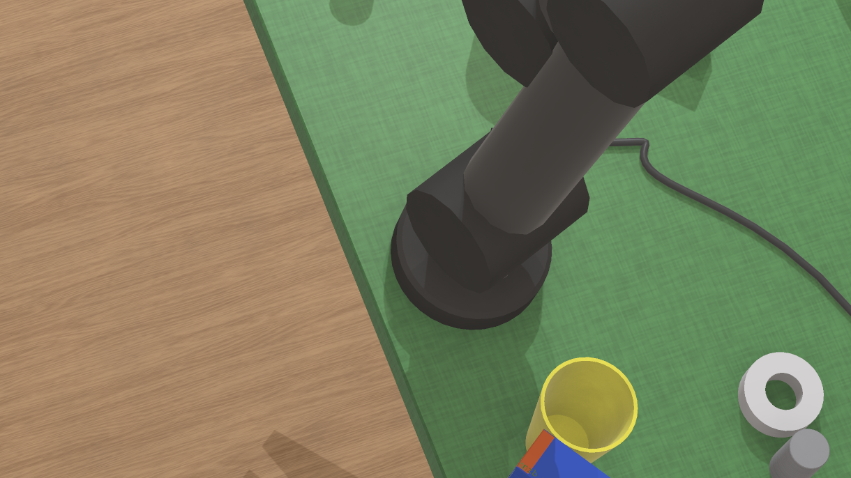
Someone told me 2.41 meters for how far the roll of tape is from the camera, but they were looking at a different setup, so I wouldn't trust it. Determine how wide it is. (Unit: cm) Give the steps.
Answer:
Distance from the camera ~ 258.9 cm
Opposite edges: (751, 365), (809, 423)
Size in pixels = sqrt((809 - 751)**2 + (423 - 365)**2) = 82 px
Focal length ~ 3160 px
True size = distance from the camera * size in pixels / focal length = 258.9 * 82 / 3160 = 6.7 cm
